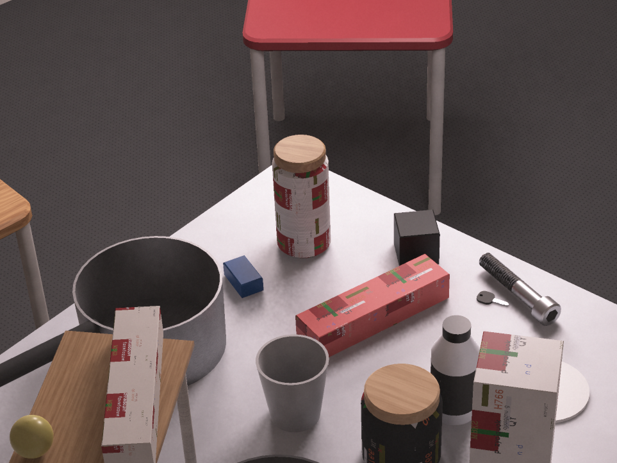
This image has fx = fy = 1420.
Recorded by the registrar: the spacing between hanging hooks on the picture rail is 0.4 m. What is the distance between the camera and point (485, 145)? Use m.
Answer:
3.42 m
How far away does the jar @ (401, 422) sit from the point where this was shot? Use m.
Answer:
1.43 m
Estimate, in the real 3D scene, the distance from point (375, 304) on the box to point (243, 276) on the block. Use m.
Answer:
0.18 m
